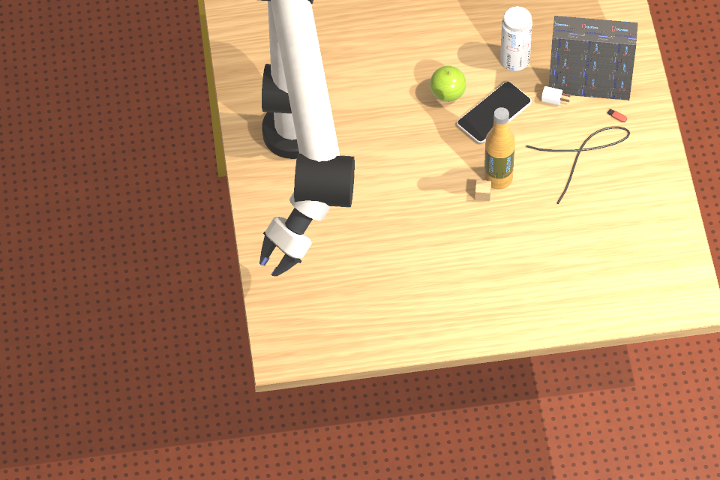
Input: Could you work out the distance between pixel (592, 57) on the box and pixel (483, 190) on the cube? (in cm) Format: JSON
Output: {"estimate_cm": 36}
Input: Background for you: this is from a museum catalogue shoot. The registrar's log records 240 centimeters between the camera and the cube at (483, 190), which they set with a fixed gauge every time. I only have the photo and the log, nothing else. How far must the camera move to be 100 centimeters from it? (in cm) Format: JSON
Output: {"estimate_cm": 140}
